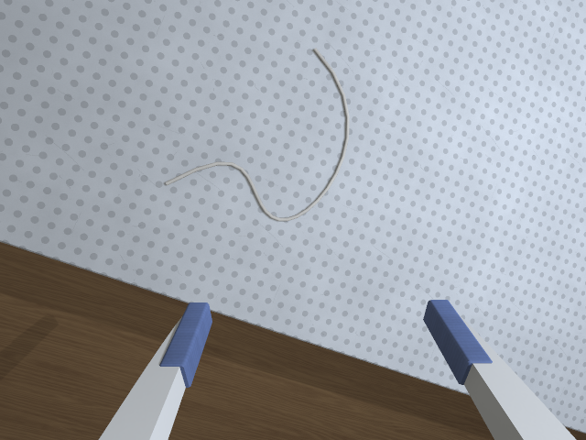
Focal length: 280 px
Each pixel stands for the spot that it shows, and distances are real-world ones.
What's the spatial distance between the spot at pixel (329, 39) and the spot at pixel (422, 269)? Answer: ~27.1 cm
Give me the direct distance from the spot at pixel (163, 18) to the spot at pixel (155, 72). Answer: ~5.2 cm
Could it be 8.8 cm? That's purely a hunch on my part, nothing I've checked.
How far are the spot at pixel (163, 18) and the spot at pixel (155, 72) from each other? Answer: ~5.2 cm
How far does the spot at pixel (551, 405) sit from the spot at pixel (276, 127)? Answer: ~49.1 cm
